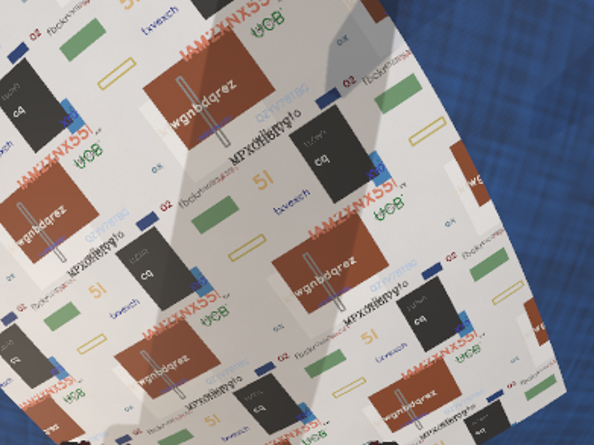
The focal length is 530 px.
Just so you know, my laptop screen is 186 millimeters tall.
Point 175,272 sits 182 millimeters from the camera.
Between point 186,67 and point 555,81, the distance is 129 millimeters.
